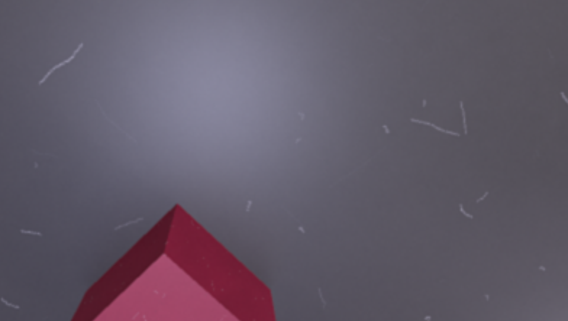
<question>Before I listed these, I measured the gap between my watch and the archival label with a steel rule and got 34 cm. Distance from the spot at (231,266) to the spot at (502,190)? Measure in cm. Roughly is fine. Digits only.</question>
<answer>12</answer>
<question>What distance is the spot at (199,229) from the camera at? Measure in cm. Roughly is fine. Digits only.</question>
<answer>25</answer>
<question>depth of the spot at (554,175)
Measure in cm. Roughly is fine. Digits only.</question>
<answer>26</answer>
